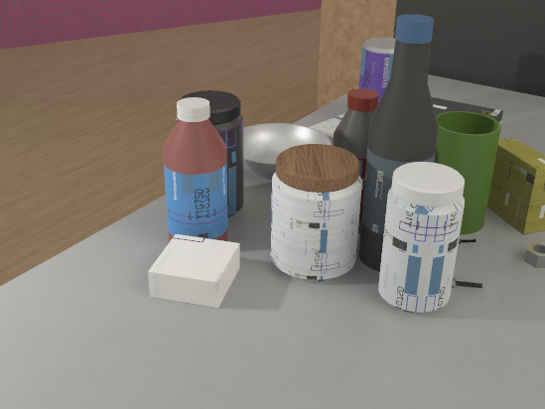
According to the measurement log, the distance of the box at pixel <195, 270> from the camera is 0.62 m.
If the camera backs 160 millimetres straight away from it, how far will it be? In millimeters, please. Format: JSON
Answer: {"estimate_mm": 780}
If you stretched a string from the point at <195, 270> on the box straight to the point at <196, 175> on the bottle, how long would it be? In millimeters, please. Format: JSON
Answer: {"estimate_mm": 91}
